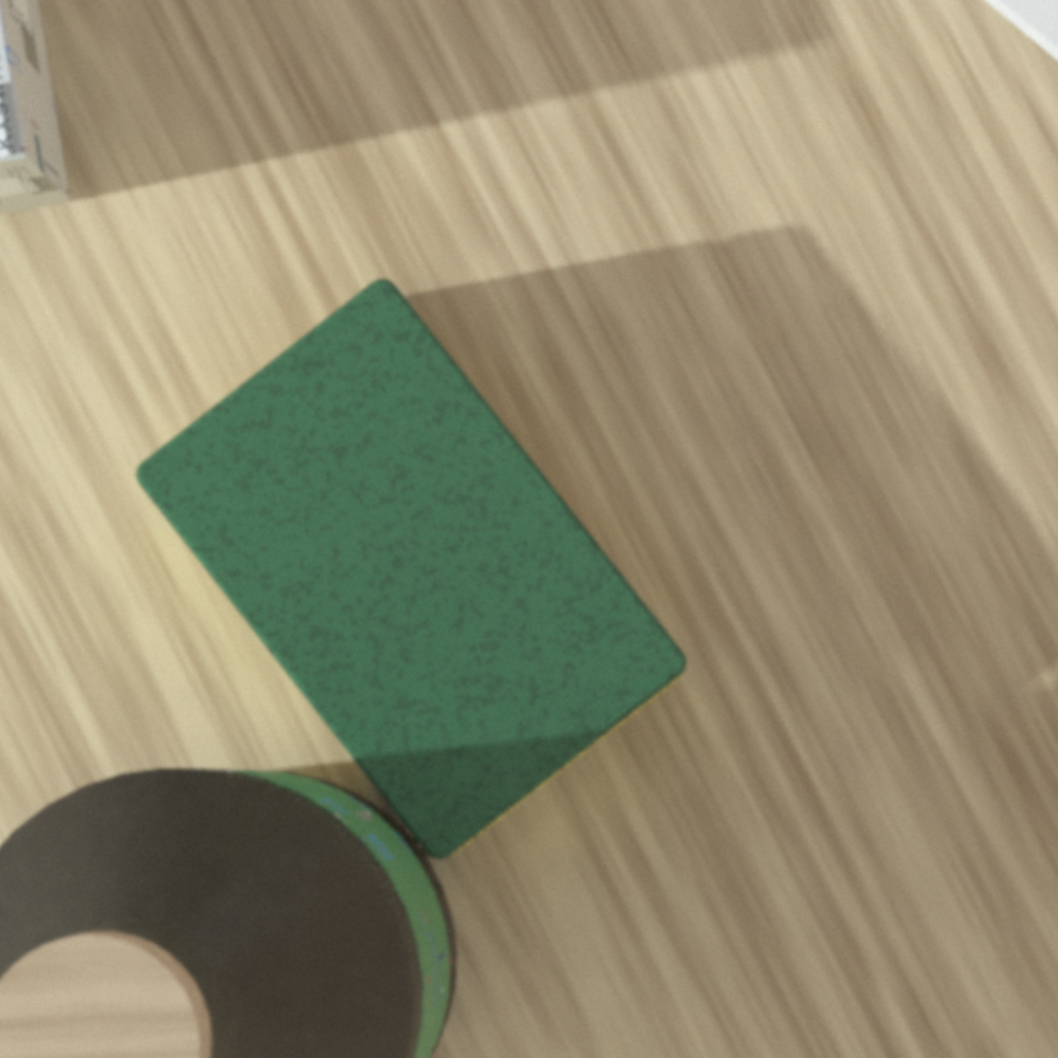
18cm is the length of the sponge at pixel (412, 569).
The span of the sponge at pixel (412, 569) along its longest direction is 18cm.
